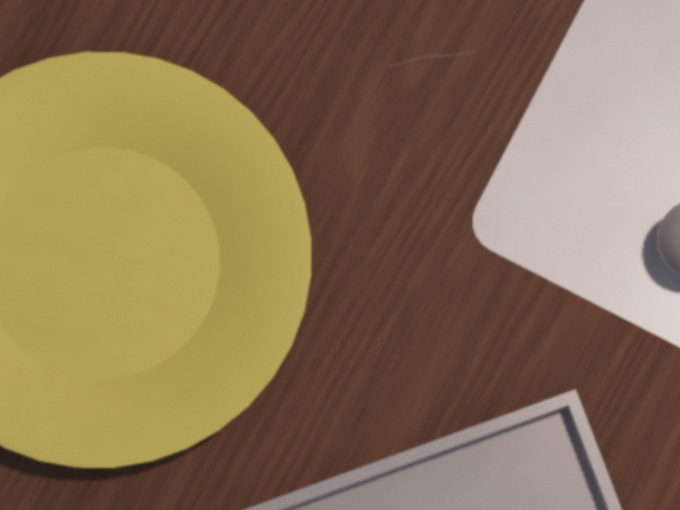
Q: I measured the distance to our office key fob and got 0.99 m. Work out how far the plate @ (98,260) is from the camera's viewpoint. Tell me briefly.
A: Close to 0.968 m.
